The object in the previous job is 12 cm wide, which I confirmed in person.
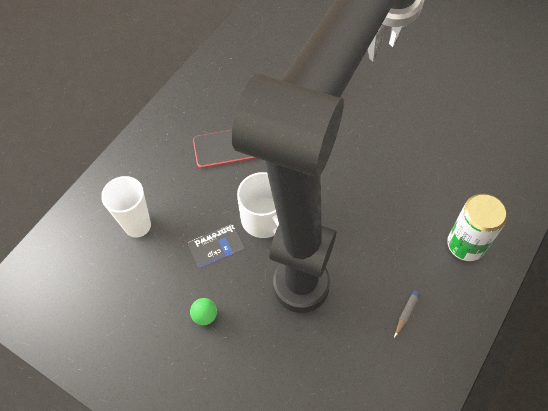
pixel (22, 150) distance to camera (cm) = 217.1
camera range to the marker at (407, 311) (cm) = 97.2
